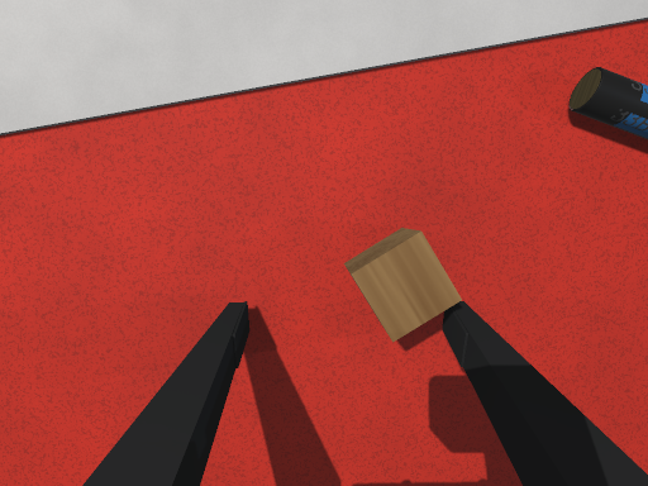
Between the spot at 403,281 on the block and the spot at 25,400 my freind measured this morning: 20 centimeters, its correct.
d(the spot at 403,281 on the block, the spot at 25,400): 20 centimeters
